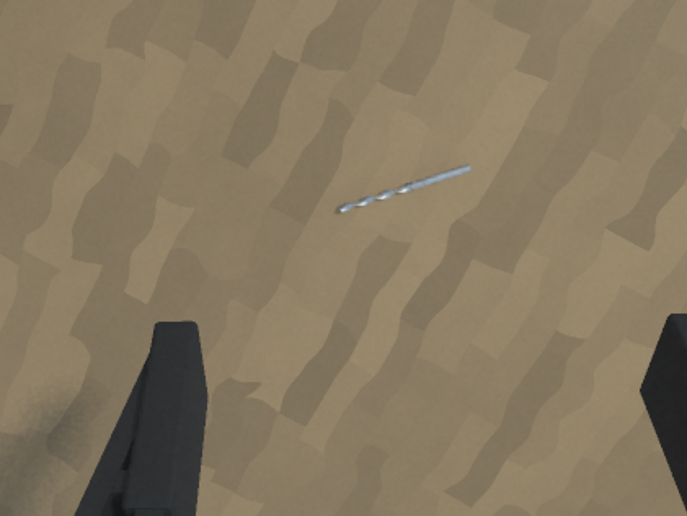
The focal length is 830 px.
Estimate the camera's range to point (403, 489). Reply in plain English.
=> Point (403, 489) sits 335 mm from the camera.
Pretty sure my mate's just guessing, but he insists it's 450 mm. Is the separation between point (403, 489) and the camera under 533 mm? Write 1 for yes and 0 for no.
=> 1
